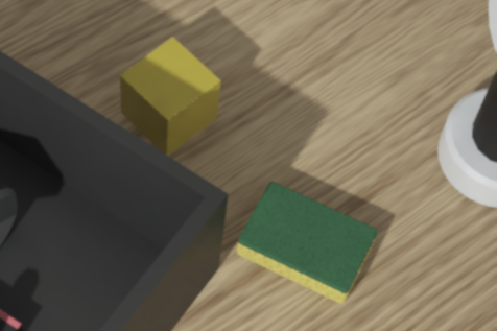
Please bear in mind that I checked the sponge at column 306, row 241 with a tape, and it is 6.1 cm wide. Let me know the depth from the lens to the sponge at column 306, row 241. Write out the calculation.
Physical size = 6.1 cm (given)
Opposite edges: (288, 278), (323, 204)
Apparent size = sqrt((323 - 288)^2 + (278 - 204)^2) = 82 px
Focal length ≈ 1260 px
Depth = focal length * physical size / apparent size = 1260 * 6.1 / 82 = 93.7 cm
